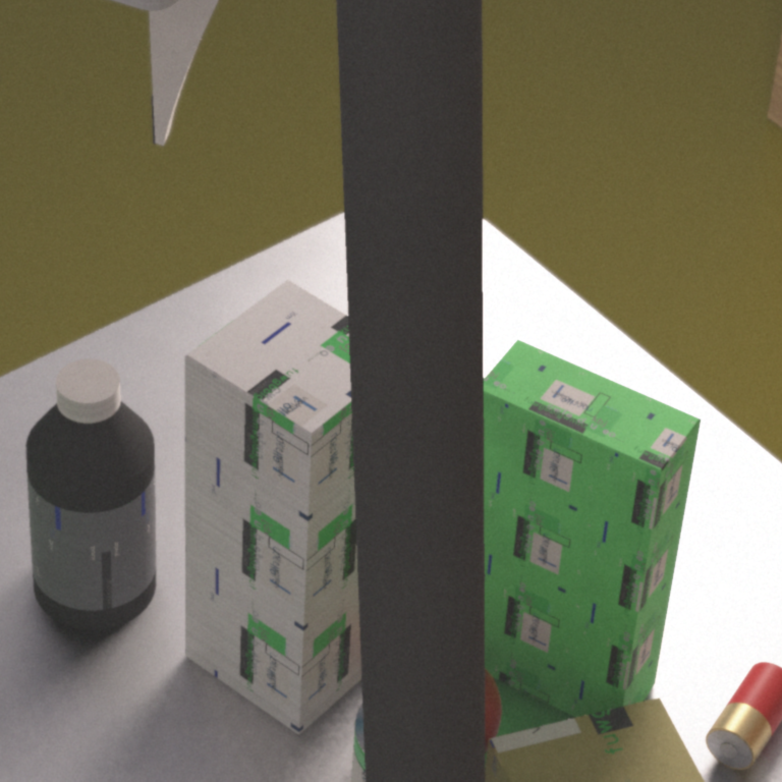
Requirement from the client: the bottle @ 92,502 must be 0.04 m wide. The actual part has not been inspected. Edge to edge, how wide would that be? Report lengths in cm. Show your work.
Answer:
Depth ≈ 133.8 cm
Opposite edges: (29, 496), (155, 492)
Apparent size = √((155 − 29)² + (496 − 492)²) = 126 px
Focal length ≈ 2790 px
True size = depth × apparent size / focal length = 133.8 × 126 / 2790 = 6.0 cm
